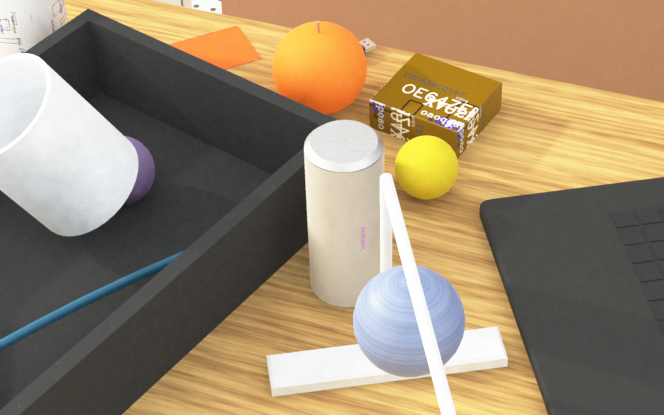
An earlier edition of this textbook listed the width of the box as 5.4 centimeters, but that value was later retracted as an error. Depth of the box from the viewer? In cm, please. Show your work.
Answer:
True span: about 8.9 cm
Edges: (383, 86), (488, 123)
Apparent span = sqrt((488 - 383)^2 + (123 - 86)^2) = 111 px
Focal length: about 1570 px
Depth = focal length * true span / apparent span = 1570 * 8.9 / 111 = 125.9 cm
